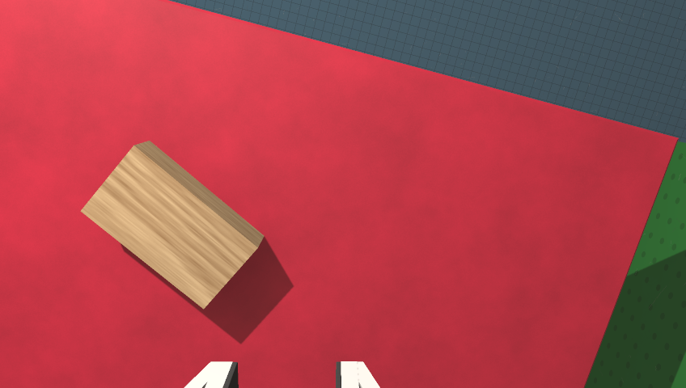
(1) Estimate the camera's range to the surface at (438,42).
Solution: roughly 111.3 centimetres
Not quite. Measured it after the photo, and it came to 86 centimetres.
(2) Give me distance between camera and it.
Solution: 86 centimetres
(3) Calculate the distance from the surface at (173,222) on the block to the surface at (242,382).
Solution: roughly 12 centimetres
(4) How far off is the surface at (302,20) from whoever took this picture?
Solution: roughly 85.4 centimetres
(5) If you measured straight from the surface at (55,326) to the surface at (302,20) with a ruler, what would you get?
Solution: roughly 61.6 centimetres
